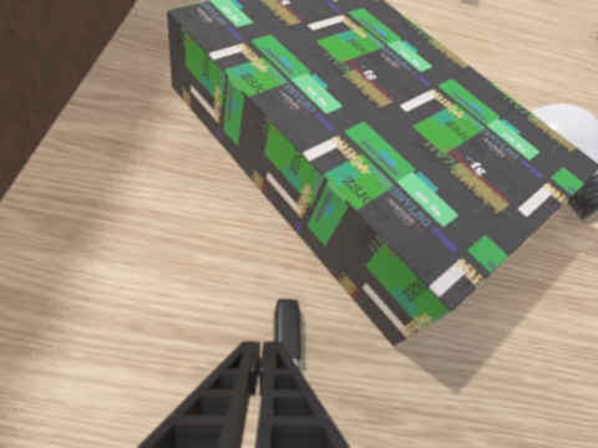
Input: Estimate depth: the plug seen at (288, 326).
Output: The z-distance from the camera to the plug seen at (288, 326) is 190 mm.
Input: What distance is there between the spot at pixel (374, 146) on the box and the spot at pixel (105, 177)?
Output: A string stretched from the spot at pixel (374, 146) on the box to the spot at pixel (105, 177) would measure 158 mm.
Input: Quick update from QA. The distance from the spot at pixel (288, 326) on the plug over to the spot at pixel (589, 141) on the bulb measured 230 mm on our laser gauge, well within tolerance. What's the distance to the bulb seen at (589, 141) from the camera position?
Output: The distance between the lens and the bulb seen at (589, 141) is 257 mm.
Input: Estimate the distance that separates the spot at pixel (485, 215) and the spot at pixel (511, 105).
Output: In the real scene, the spot at pixel (485, 215) and the spot at pixel (511, 105) are separated by 102 mm, point to point.
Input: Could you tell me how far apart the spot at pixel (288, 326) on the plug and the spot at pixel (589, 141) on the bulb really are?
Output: The Euclidean distance from the spot at pixel (288, 326) on the plug to the spot at pixel (589, 141) on the bulb measures 230 mm.
